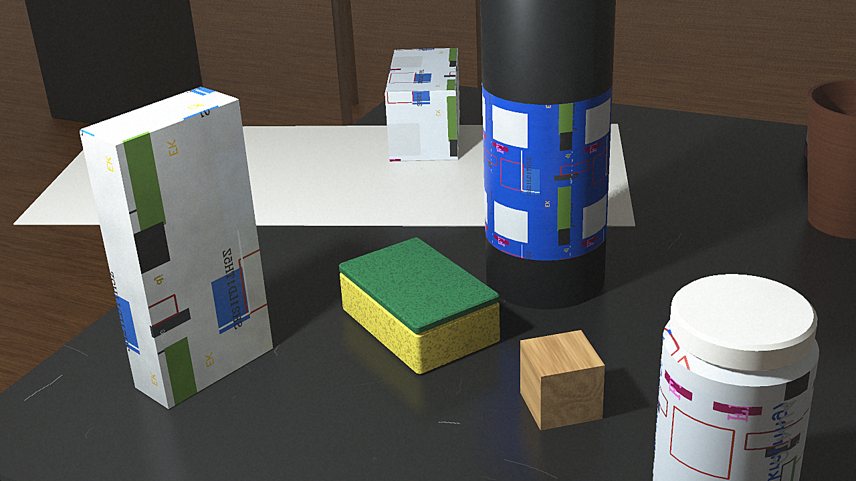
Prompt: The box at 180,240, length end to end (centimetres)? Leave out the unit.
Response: 18.6

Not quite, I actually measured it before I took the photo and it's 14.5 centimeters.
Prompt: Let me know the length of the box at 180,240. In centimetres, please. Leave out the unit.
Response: 14.5

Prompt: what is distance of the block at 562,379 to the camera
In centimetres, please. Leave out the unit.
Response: 48.2

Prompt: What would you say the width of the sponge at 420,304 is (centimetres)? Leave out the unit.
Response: 5.9

